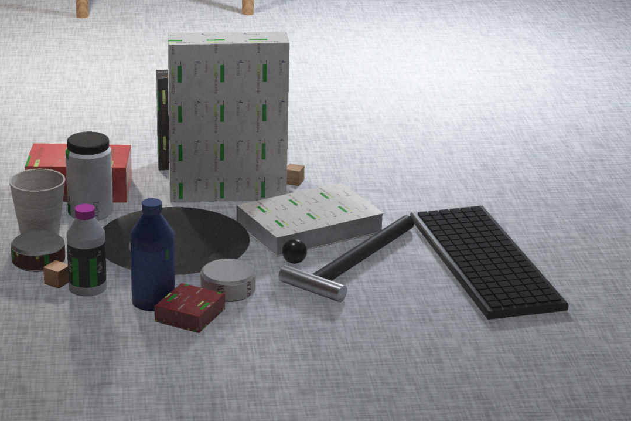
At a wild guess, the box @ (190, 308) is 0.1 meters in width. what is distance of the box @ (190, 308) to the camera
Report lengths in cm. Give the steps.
Actual size ≈ 8.7 cm
Endpoints: (161, 300), (218, 314)
Apparent size = √((218 - 161)² + (314 - 300)²) = 59 px
Focal length ≈ 1610 px
Depth = focal length · actual size / apparent size = 1610 · 8.7 / 59 = 237.4 cm
